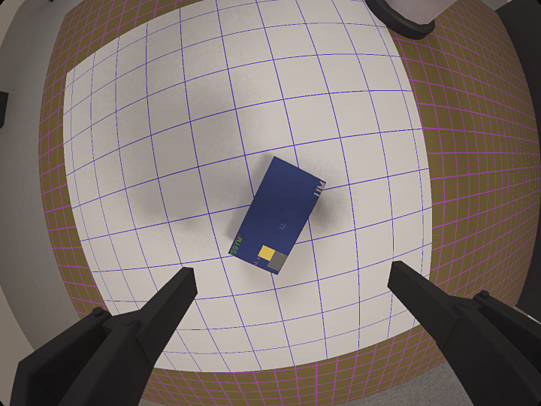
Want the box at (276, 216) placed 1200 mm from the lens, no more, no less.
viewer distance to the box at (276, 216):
139 mm.
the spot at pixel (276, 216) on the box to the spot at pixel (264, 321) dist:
115 mm.
